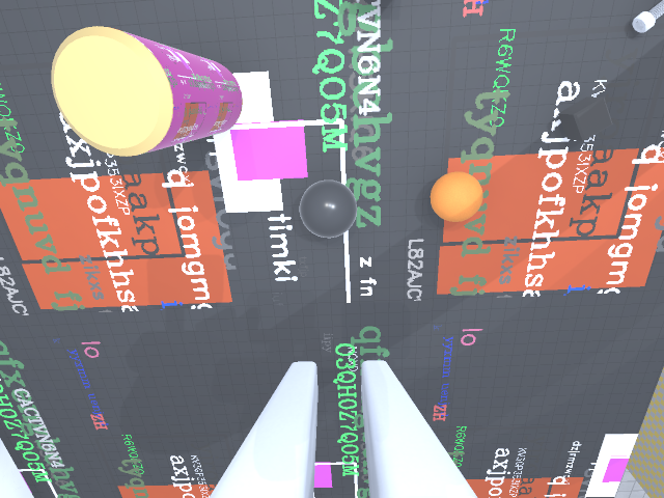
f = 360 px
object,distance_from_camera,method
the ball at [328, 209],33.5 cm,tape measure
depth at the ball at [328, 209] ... 33.5 cm
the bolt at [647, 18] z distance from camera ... 30.9 cm
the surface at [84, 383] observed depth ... 49.7 cm
